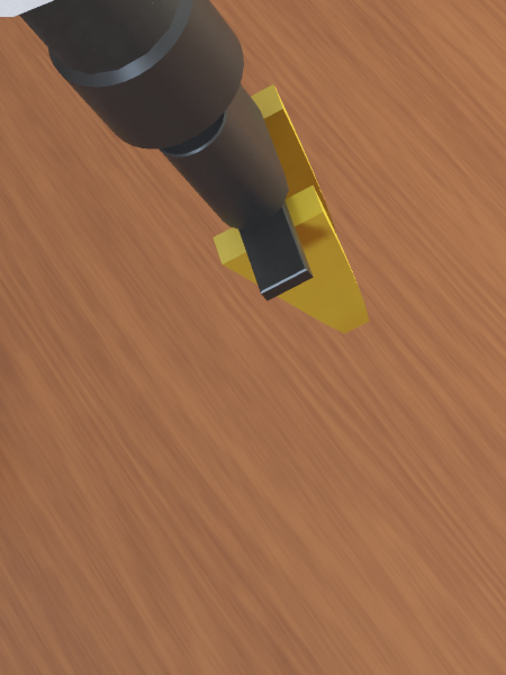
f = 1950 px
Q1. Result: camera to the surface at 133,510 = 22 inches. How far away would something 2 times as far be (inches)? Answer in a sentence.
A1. That comes to 44 inches.

